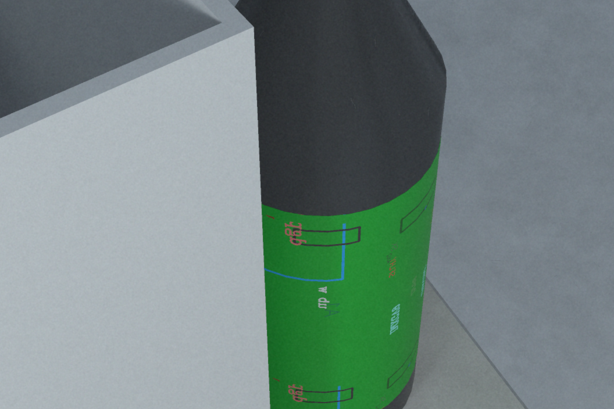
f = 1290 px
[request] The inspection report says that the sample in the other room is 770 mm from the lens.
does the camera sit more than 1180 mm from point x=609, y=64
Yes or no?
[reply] Yes
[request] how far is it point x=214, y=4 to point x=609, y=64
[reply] ~1528 mm
